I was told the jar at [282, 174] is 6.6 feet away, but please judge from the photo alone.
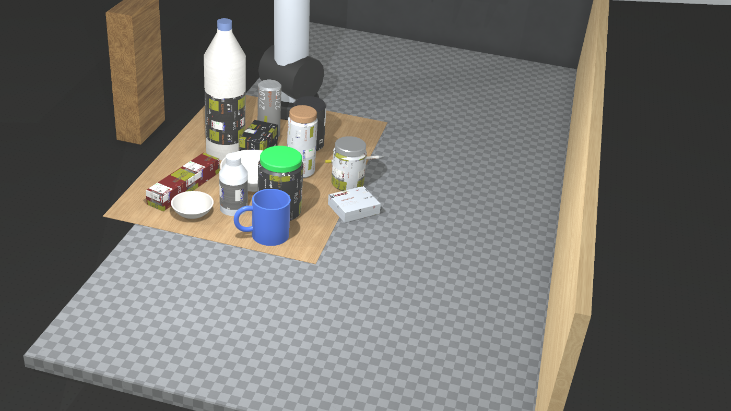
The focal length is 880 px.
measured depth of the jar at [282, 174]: 5.6 feet.
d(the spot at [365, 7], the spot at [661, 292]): 4.2 feet.
